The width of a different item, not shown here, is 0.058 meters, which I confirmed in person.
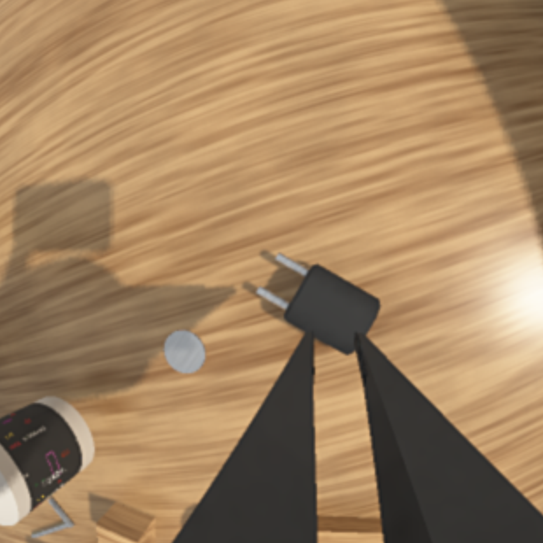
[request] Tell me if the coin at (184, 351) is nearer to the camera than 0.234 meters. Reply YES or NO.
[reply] YES.
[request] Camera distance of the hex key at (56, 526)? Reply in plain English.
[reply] Seen from the camera, the hex key at (56, 526) lies at a depth of 0.22 meters.
